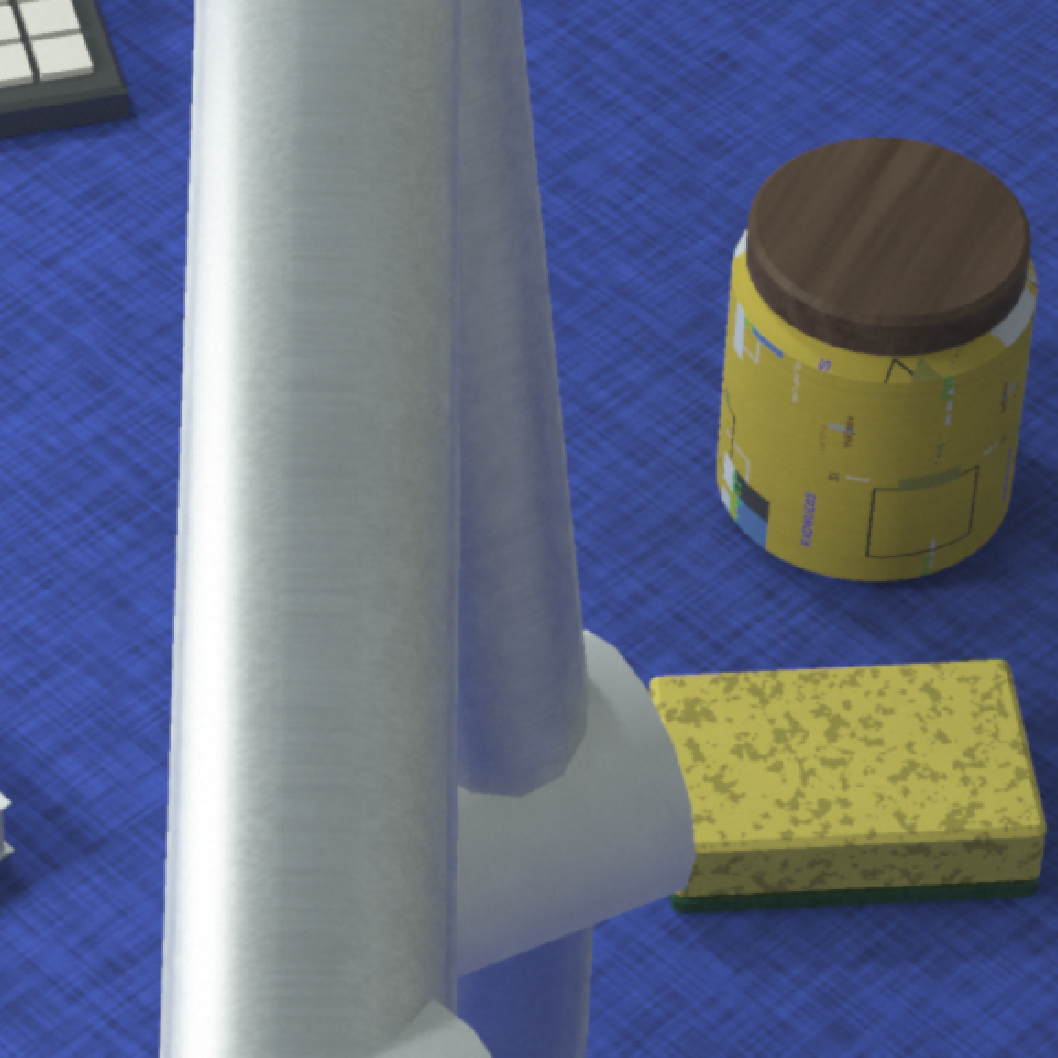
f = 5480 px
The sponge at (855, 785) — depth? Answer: 1.47 metres from the camera.
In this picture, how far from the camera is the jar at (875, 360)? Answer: 1.5 metres.
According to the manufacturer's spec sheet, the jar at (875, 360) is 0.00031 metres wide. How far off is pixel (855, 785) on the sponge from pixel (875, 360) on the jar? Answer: roughly 0.12 metres
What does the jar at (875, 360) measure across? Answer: 0.00031 metres can't be right. It looks like about 0.08 metres.
